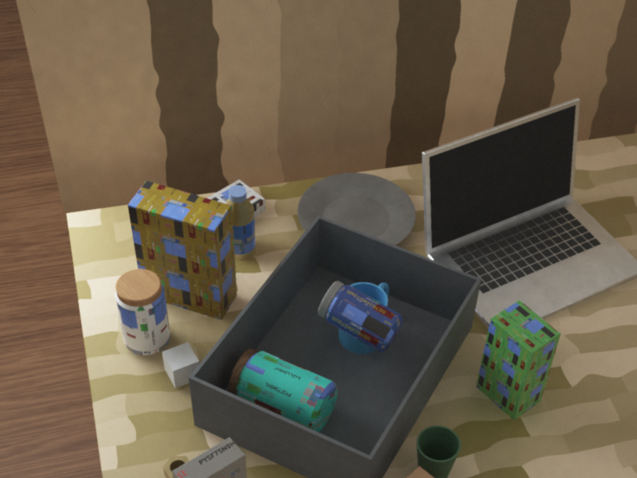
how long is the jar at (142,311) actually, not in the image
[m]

About 0.14 meters.

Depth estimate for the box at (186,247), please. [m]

About 1.67 meters.

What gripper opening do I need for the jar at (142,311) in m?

About 0.07 meters.

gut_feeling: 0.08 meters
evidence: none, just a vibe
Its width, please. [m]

About 0.07 meters.

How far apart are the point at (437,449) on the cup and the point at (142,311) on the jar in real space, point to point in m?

About 0.5 meters.

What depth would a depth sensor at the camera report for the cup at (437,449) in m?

About 1.6 meters.

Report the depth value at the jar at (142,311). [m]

About 1.64 meters.

